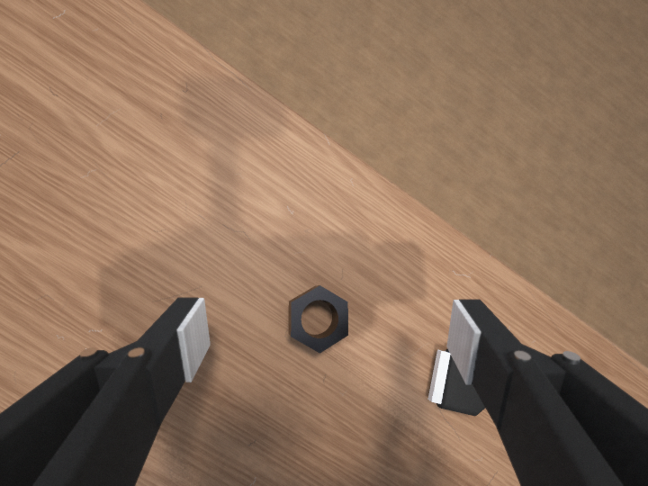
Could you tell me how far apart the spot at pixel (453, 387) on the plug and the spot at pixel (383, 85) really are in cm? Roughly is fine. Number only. 128
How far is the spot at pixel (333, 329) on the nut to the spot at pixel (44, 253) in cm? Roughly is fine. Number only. 16
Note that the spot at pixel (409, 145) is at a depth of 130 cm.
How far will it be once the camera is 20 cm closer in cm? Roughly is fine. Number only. 110
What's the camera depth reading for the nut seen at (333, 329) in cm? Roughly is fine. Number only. 20
